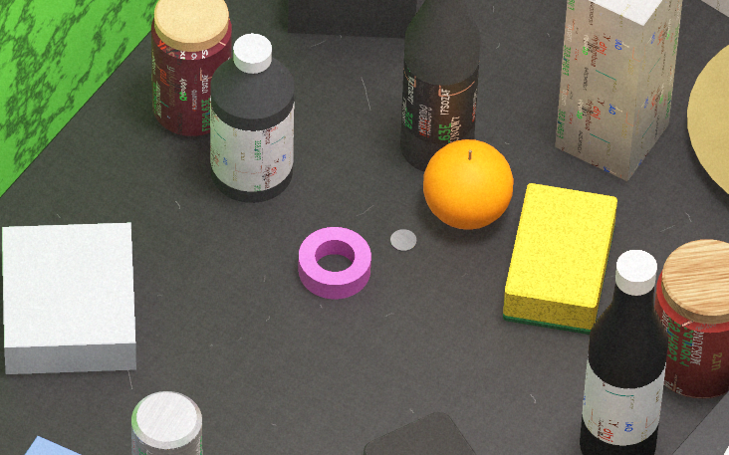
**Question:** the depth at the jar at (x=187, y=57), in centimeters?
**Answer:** about 408 cm

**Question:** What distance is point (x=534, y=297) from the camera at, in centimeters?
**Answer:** about 402 cm

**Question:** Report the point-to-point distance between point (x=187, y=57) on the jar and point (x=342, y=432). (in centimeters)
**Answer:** about 33 cm

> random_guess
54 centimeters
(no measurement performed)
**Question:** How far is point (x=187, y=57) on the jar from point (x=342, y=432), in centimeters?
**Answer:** about 33 cm

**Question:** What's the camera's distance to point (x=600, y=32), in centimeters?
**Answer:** about 402 cm

